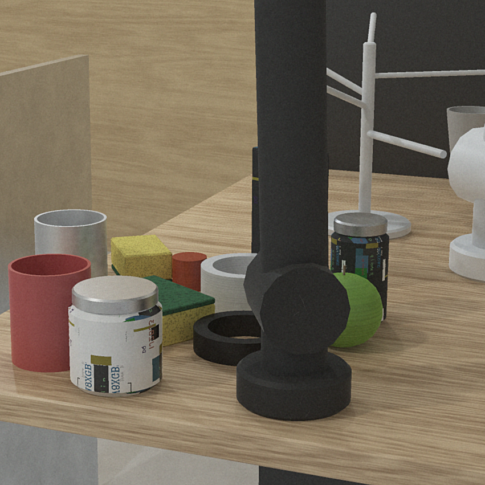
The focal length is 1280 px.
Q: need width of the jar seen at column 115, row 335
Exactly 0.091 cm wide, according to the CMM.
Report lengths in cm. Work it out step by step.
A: 0.091 cm can't be right, so I'll go by the picture.
Depth ≈ 119.9 cm
Endpoints: (69, 336), (162, 335)
Apparent span = √((162 - 69)² + (336 - 335)²) = 93 px
Actual span = depth · apparent span / focal length = 119.9 · 93 / 1280 = 8.7 cm
